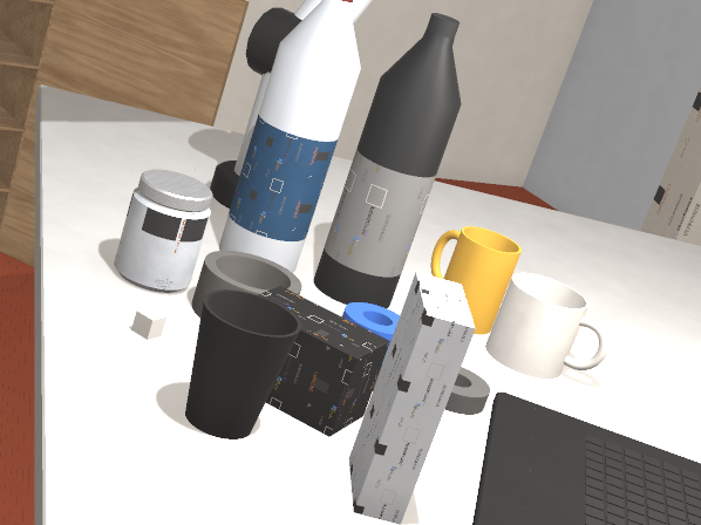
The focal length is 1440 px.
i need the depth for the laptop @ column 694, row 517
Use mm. Approx. 1281 mm
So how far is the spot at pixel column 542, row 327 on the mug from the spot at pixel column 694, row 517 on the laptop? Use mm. Approx. 282 mm
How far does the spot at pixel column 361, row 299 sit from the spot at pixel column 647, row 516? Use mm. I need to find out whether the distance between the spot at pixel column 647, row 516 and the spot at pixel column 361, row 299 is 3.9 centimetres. Approx. 410 mm
